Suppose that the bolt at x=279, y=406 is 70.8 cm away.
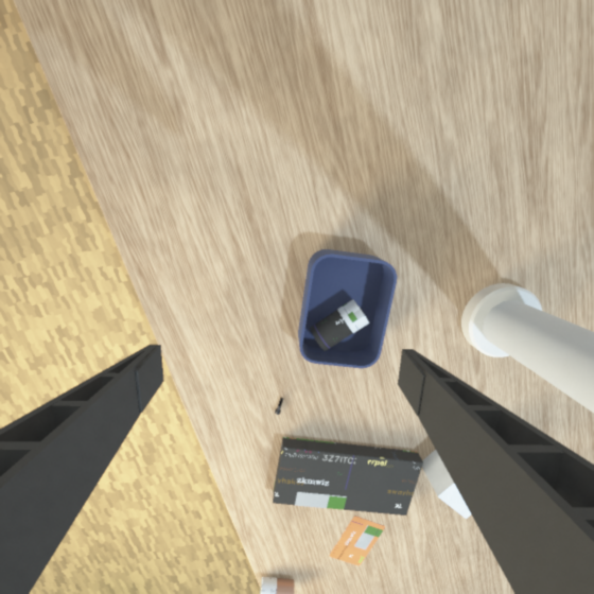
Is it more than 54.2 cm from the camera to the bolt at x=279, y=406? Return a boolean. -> true
